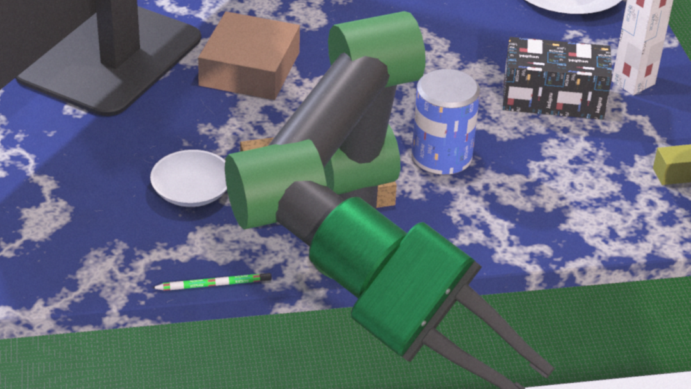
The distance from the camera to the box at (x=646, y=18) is 182 centimeters.
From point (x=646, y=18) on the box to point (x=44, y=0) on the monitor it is 74 centimeters.
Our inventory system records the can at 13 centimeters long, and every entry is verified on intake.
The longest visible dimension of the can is 13 centimeters.
